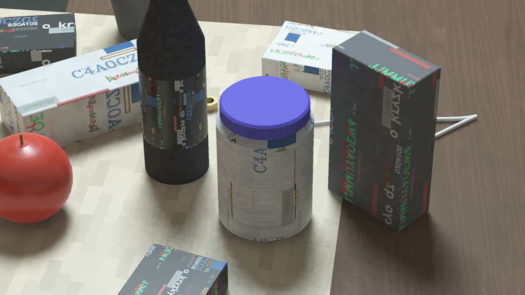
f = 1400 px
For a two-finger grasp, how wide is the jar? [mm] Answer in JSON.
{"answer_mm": 81}
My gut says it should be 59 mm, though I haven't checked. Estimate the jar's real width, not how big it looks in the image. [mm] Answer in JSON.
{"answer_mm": 81}
